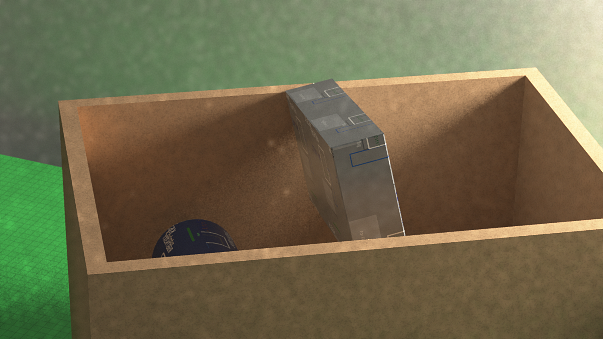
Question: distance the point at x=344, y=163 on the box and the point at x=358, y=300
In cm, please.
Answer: 9.9 centimeters

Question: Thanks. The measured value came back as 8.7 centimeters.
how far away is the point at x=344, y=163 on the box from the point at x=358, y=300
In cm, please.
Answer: 8.7 centimeters

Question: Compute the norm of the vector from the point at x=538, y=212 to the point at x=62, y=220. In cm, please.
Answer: 41.3 centimeters

